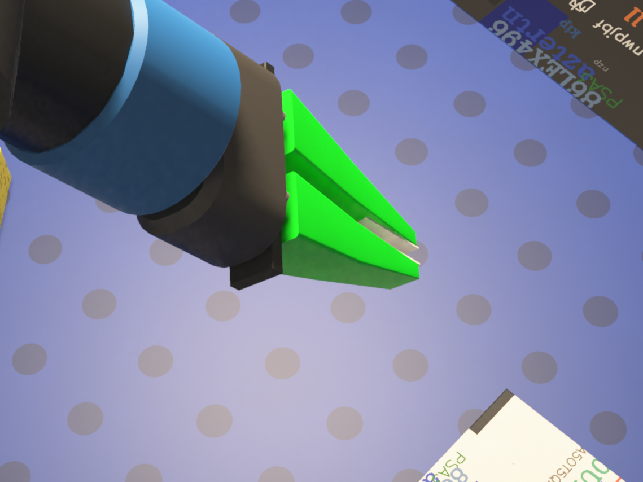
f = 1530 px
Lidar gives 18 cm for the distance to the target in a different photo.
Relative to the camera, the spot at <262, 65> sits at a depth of 58.3 cm.
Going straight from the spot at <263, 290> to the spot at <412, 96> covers 16.7 cm.
